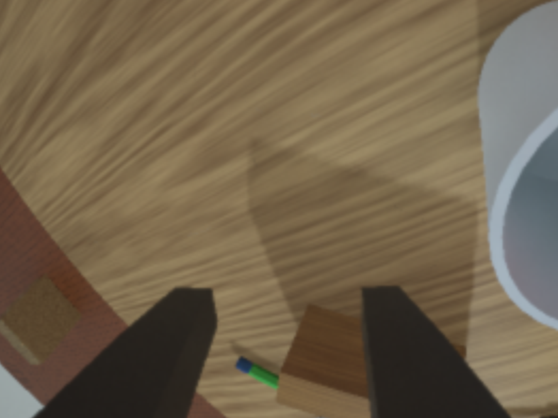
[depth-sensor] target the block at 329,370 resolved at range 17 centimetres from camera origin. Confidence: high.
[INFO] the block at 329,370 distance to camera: 17 centimetres
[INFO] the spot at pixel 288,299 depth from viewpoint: 20 centimetres
